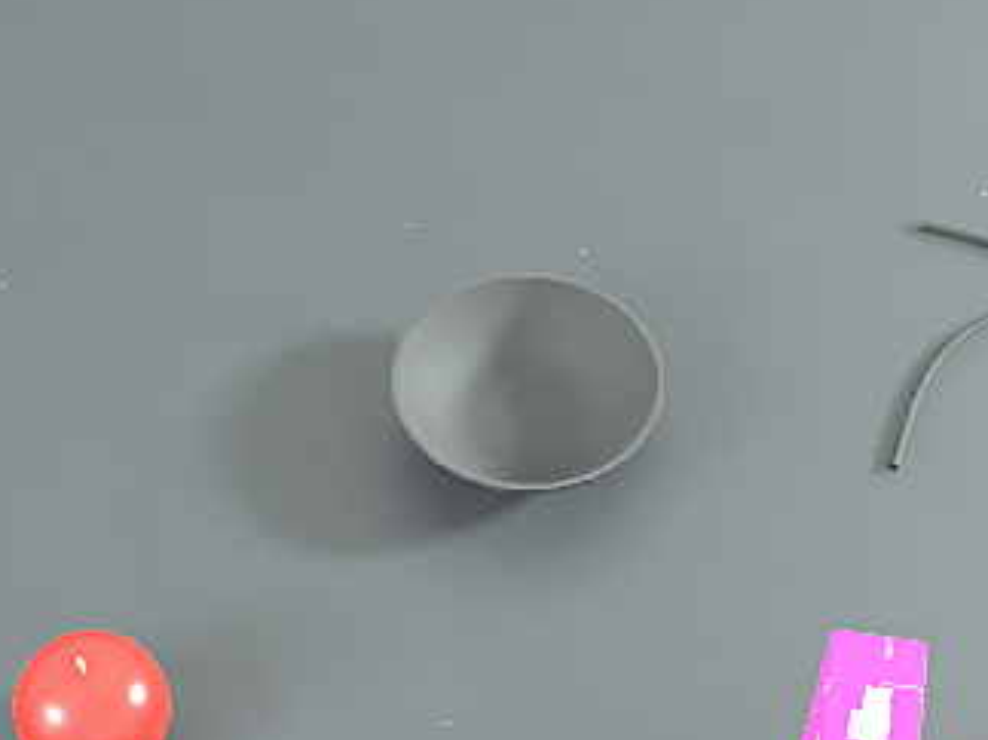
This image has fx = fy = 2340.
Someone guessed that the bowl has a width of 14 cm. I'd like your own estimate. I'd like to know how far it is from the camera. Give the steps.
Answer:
Real span ≈ 14.0 cm
Opposite edges: (393, 383), (662, 383)
Span in the image = 662 - 393 = 269 px
Distance from the camera = focal length * real span / span in the image = 2340 * 14.0 / 269 = 121.8 cm
